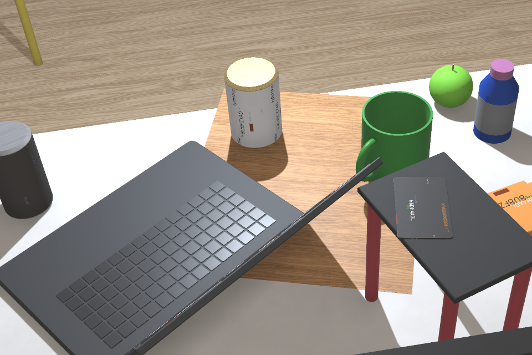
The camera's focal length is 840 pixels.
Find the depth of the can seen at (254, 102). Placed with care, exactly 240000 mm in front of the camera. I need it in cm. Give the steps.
240000 mm can't be right, so I'll go by the picture.
True size ≈ 7.1 cm
Edges: (228, 106), (280, 99)
Size in pixels = sqrt((280 - 228)^2 + (106 - 99)^2) = 52 px
Distance = focal length * true size / size in pixels = 840 * 7.1 / 52 = 114.7 cm
